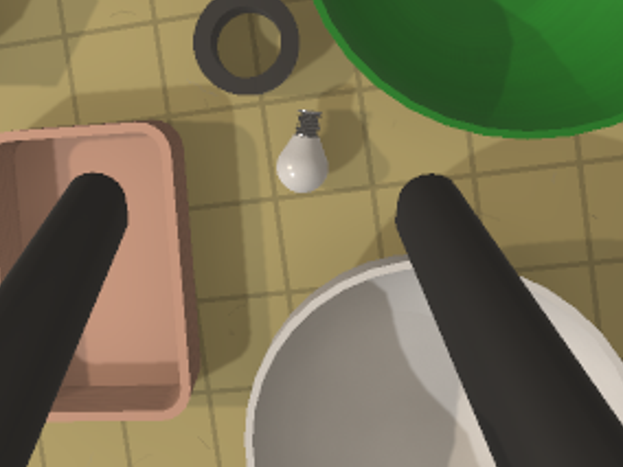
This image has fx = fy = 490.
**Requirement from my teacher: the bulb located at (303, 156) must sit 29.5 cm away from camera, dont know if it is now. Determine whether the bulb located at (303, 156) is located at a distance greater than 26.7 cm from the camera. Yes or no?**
No

